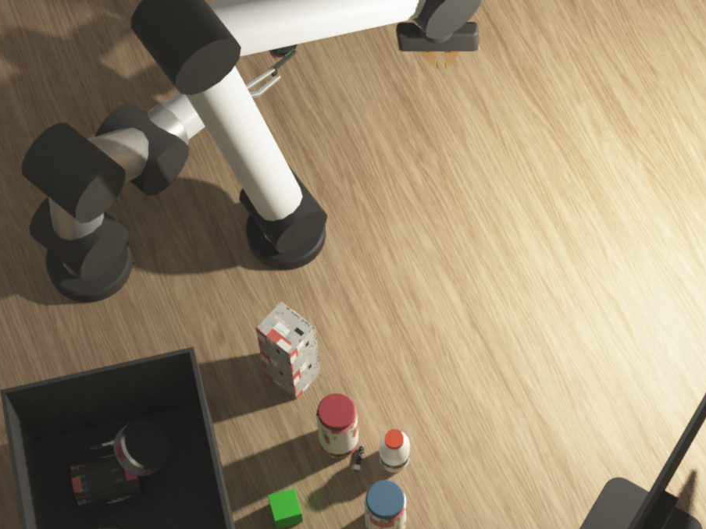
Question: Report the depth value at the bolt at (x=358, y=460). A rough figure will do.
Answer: The depth is 2.8 m.

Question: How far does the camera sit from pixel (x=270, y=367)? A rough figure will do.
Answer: The depth is 2.8 m.

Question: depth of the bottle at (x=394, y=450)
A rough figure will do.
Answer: 2.7 m from the camera.

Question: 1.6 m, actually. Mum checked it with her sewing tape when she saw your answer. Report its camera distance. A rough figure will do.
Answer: The depth is 1.6 m.

